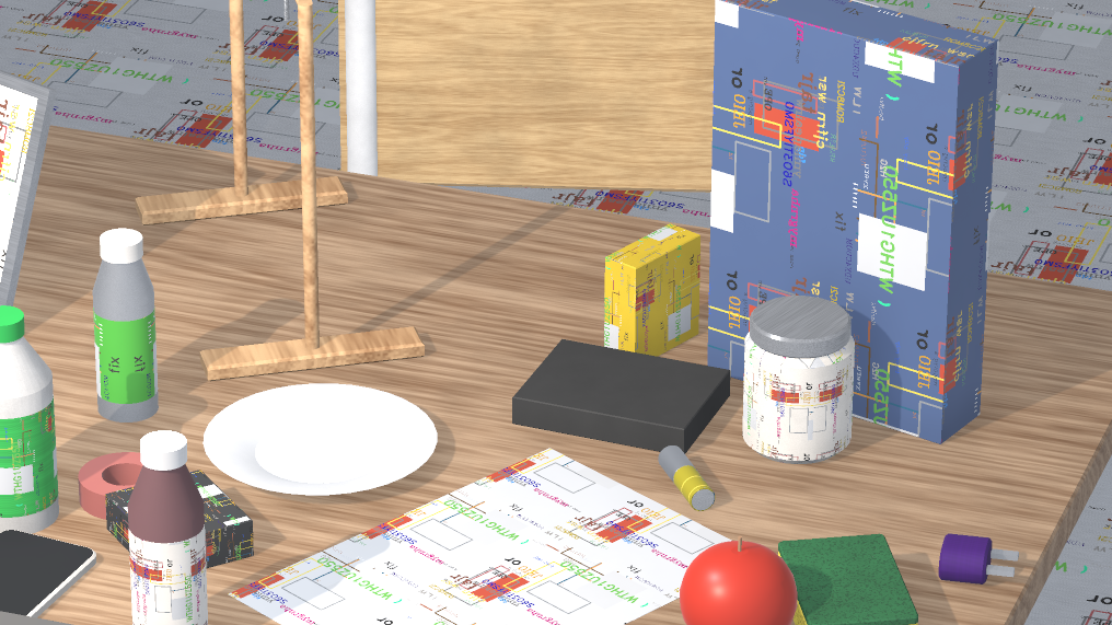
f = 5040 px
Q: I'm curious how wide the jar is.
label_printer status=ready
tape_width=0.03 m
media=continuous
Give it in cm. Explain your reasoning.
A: Depth ≈ 351.4 cm
Edges: (744, 378), (853, 381)
Size in pixels = √((853 - 744)² + (381 - 378)²) = 109 px
Actual size = depth · size in pixels / focal length = 351.4 · 109 / 5040 = 7.6 cm
